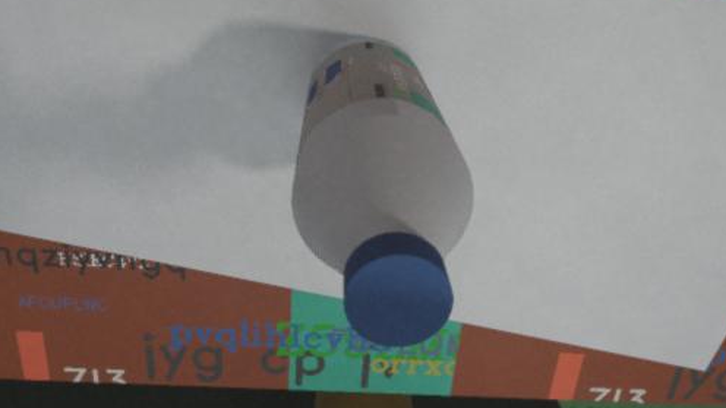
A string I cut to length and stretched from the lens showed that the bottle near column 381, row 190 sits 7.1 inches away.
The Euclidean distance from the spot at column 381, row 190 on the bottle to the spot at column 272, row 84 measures 6.8 inches.
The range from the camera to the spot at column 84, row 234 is 14.4 inches.
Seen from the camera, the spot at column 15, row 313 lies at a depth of 15.3 inches.
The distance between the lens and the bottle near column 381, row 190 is 7.1 inches.
